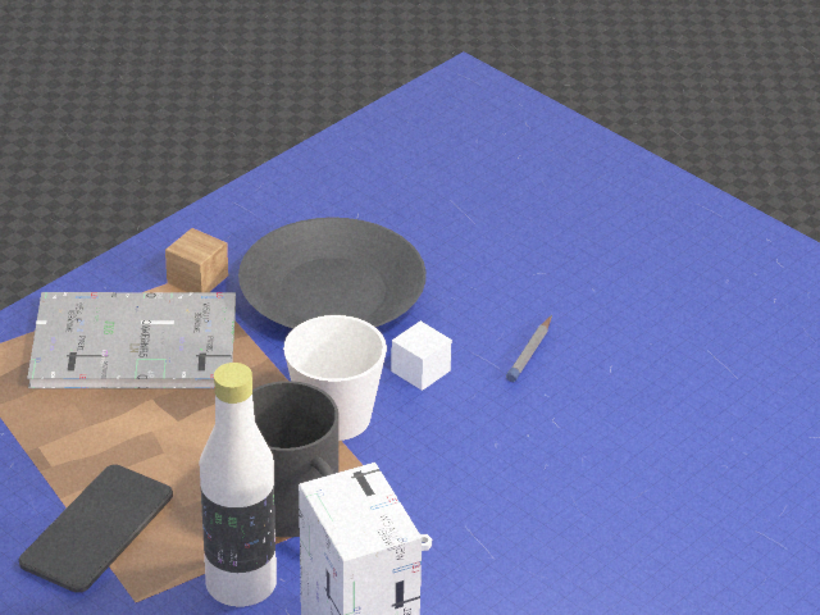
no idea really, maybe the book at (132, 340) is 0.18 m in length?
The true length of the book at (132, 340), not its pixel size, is 0.19 m.
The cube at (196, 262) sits 2.28 m from the camera.
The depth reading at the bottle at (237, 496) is 1.91 m.
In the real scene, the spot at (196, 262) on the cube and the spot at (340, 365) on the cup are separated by 0.2 m, point to point.
